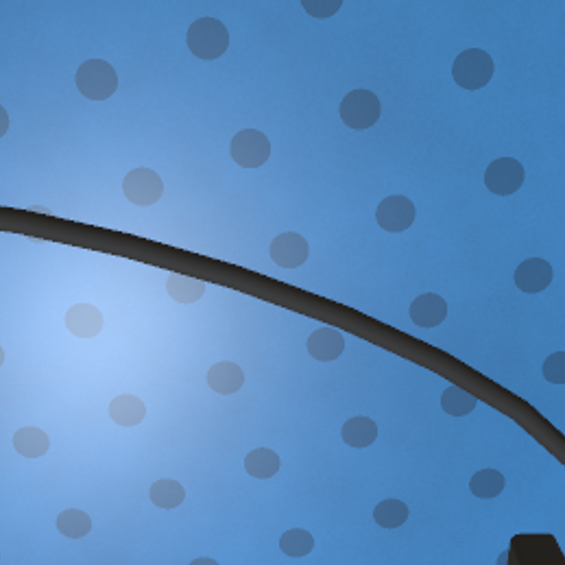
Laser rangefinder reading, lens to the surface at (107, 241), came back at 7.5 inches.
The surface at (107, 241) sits 7.5 inches from the camera.
